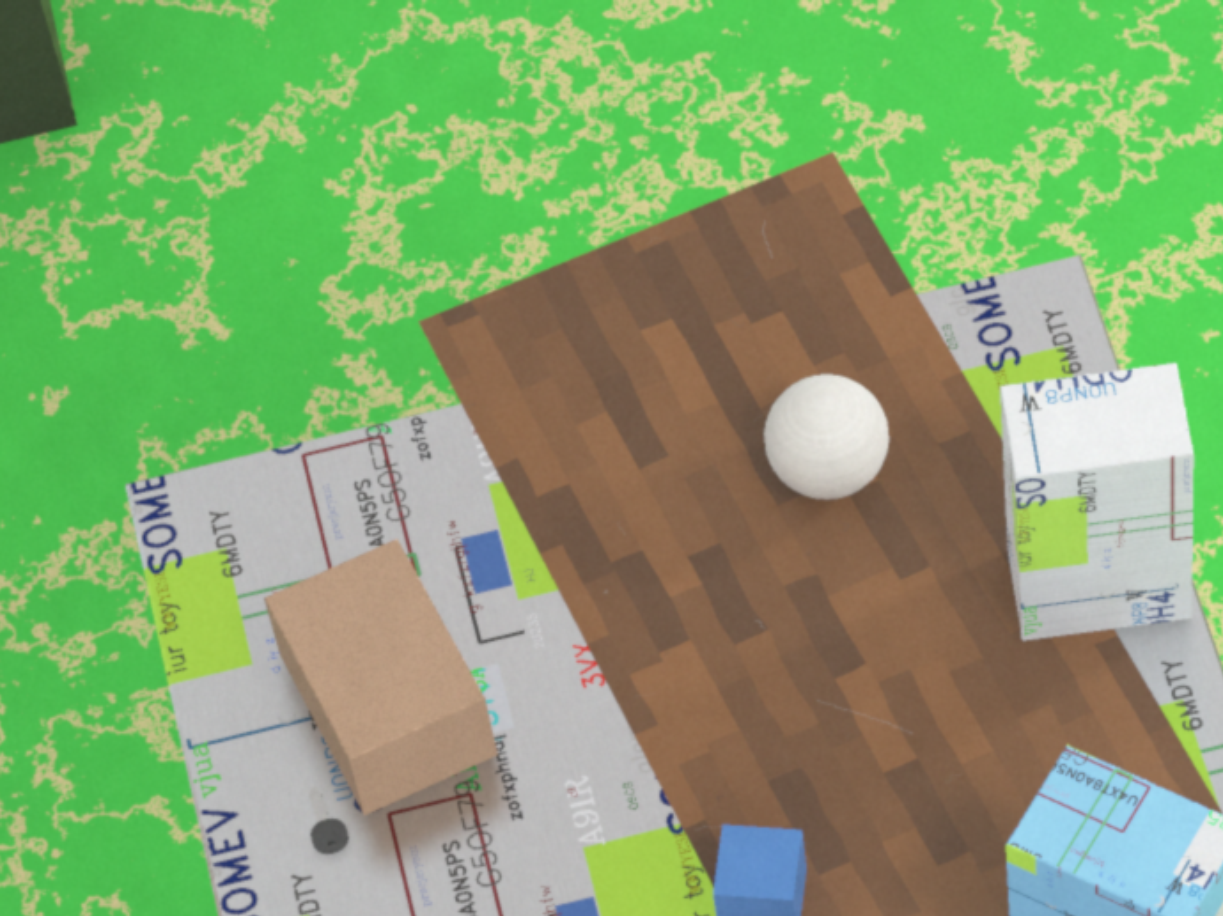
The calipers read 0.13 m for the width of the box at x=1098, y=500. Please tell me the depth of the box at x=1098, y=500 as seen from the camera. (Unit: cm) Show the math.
True size = 13.0 cm (given)
Edge pixels: (1007, 513), (1191, 489)
Size in the image = √((1191 − 1007)² + (513 − 489)²) = 186 px
Focal length ≈ 5110 px
Depth = focal length × true size ÷ size in the image = 5110 × 13.0 ÷ 186 = 357.2 cm
